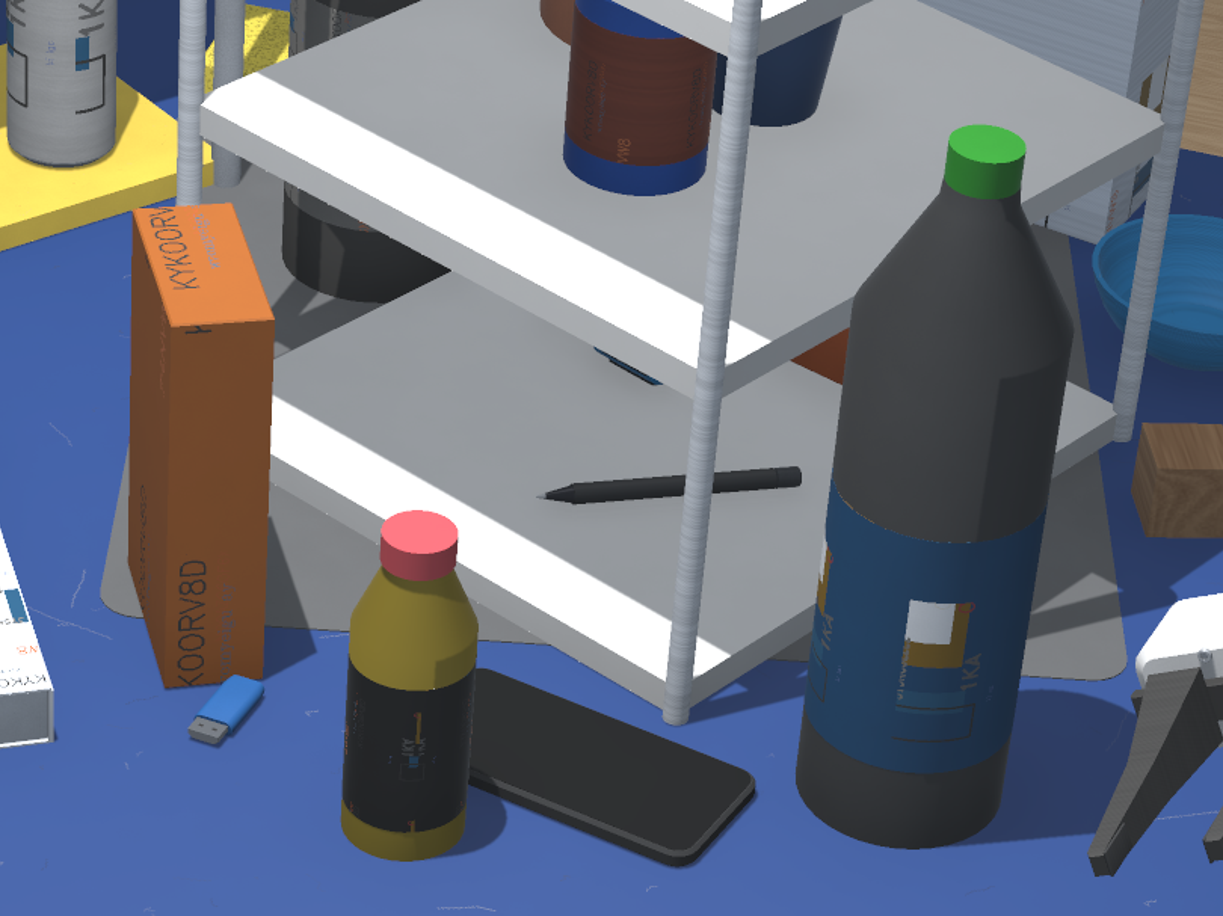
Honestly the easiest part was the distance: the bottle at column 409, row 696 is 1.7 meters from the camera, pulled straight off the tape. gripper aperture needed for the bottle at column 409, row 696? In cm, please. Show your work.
Depth ~ 170.0 cm, as given
Opposite edges: (348, 682), (473, 689)
Span in pixels = sqrt((473 - 348)**2 + (689 - 682)**2) = 125 px
Focal length ~ 4350 px
Actual span = depth * span in pixels / focal length = 170.0 * 125 / 4350 = 4.9 cm
